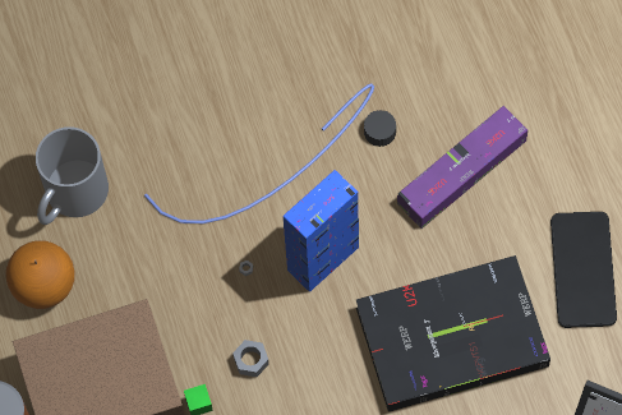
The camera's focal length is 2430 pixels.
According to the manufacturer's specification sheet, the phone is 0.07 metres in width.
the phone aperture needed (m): 0.07
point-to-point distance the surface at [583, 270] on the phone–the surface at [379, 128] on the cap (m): 0.31
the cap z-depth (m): 3
